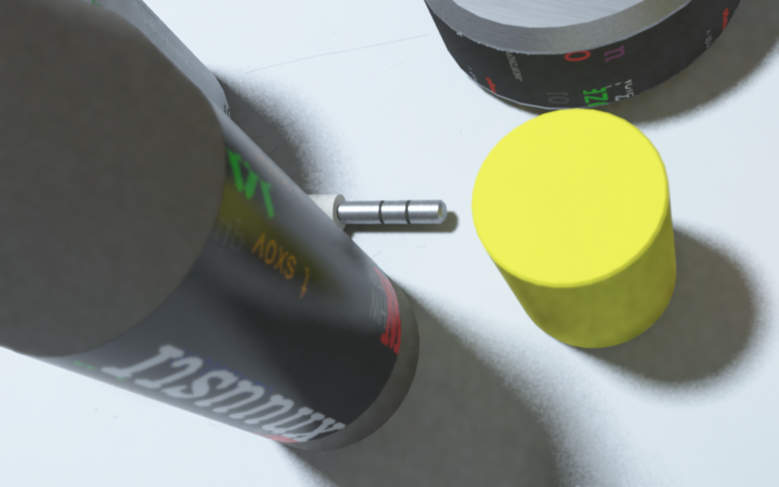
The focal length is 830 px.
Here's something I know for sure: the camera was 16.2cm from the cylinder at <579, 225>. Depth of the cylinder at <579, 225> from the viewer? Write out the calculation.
Distance from the camera = 16.2 cm (as stated)
No estimate is needed, so the answer is 16.2 cm.
